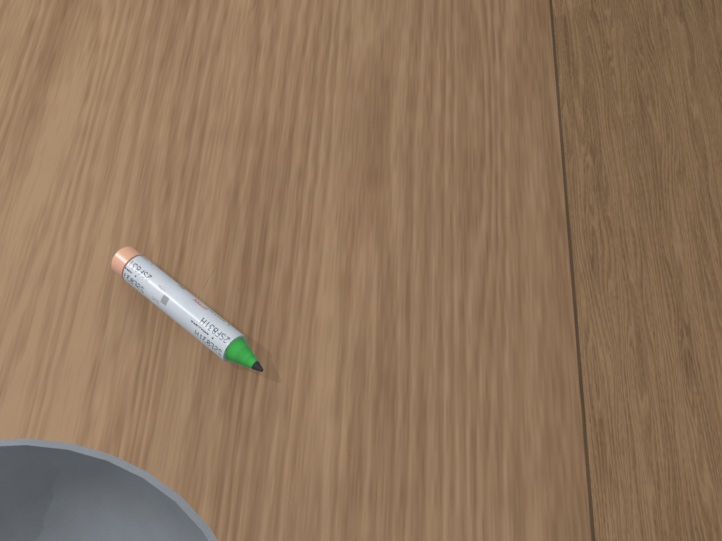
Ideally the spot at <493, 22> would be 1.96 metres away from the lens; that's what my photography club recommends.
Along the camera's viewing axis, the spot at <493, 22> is 0.73 metres out.
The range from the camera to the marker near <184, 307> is 0.58 metres.
